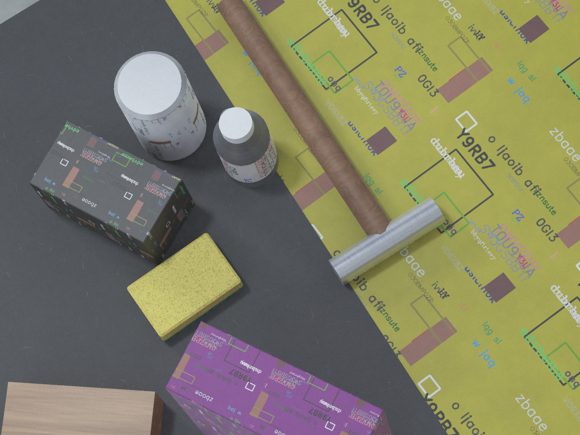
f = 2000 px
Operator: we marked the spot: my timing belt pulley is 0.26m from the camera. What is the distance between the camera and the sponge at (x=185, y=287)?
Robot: 1.83m
